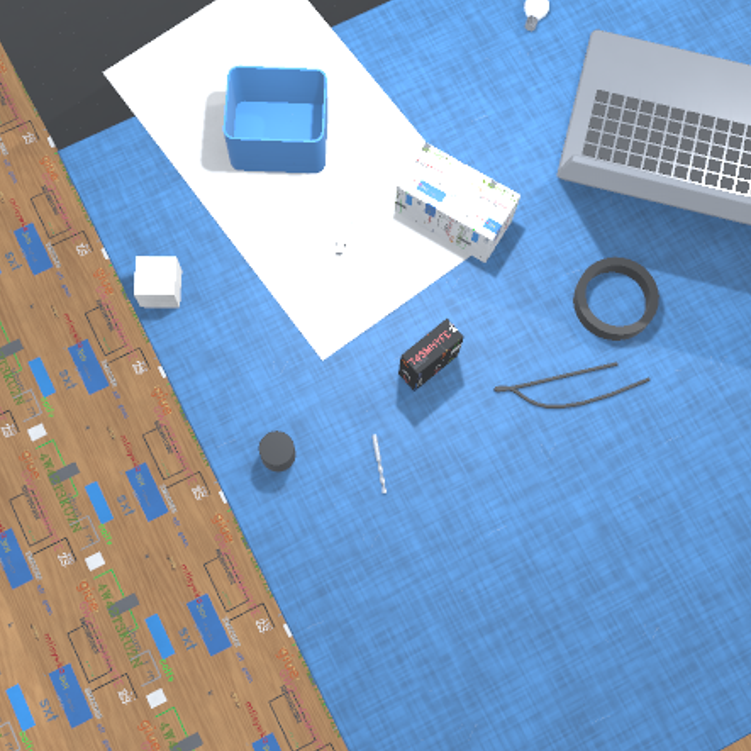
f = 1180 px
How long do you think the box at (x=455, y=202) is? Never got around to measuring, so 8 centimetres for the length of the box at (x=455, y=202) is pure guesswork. 13 centimetres.
